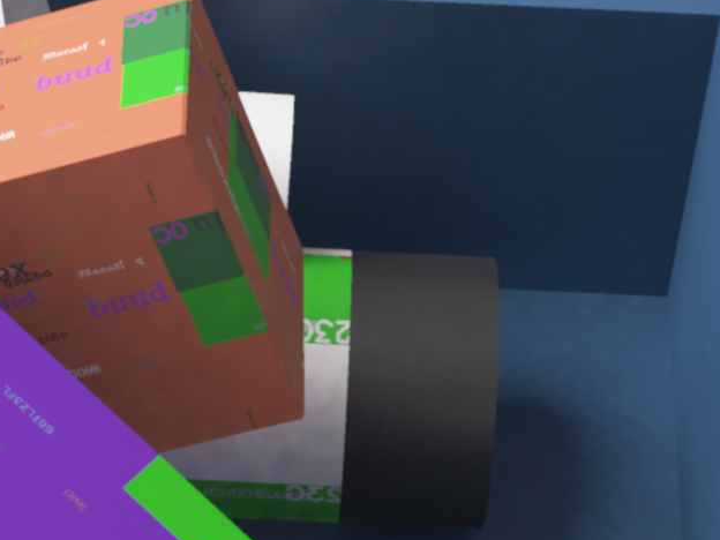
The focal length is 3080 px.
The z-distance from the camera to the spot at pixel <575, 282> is 93.6 centimeters.
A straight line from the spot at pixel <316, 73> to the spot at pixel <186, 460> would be 12.1 centimeters long.
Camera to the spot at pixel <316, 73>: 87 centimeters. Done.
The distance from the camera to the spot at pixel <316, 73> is 87 centimeters.
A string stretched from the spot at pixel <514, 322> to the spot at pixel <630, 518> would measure 7.9 centimeters.
